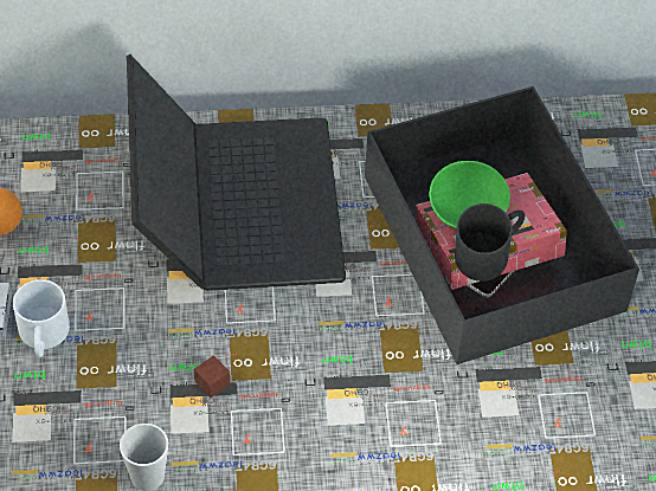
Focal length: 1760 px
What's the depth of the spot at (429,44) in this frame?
~307 centimetres.
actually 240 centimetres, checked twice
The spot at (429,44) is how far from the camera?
240 centimetres.
